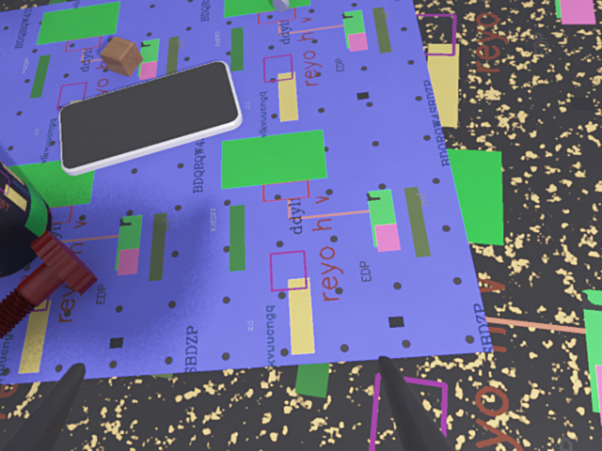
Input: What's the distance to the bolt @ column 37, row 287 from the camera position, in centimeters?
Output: 32.7
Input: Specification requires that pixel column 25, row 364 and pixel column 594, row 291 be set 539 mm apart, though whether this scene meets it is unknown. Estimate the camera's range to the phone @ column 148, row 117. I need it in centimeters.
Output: 41.3
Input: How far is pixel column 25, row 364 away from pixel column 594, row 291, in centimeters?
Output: 37.2
